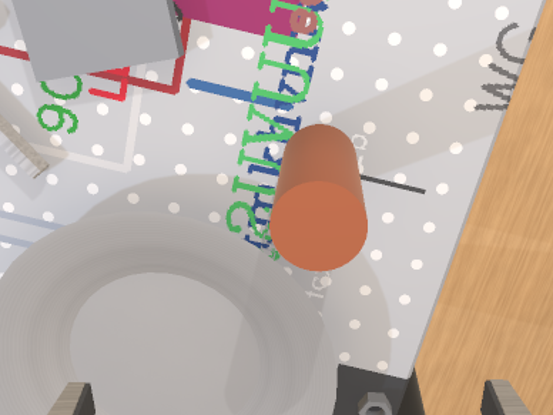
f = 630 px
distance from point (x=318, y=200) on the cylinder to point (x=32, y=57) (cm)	12.4
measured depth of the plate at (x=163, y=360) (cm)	27.9
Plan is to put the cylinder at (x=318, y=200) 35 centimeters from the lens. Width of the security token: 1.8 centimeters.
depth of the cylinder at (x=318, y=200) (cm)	18
